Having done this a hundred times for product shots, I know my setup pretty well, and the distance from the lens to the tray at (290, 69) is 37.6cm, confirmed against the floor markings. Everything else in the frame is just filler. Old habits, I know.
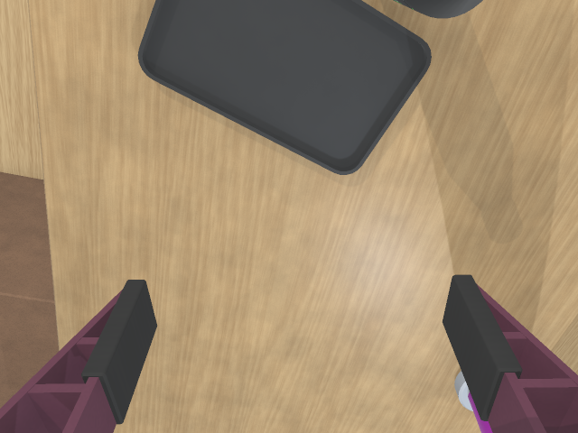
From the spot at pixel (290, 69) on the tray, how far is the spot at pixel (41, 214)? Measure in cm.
120.9cm
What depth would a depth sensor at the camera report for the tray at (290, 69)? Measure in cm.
37.6cm
